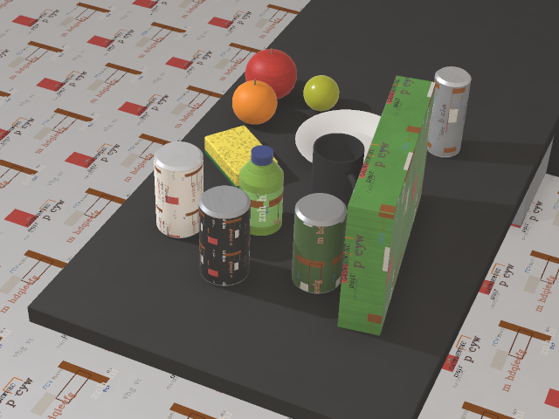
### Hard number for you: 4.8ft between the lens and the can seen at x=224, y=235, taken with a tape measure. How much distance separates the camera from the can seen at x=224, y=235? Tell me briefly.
4.8ft, as you mentioned.

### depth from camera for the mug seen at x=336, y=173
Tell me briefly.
The camera is 5.1ft from the mug seen at x=336, y=173.

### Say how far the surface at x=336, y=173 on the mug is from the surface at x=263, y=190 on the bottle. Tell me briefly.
I get 0.3ft.

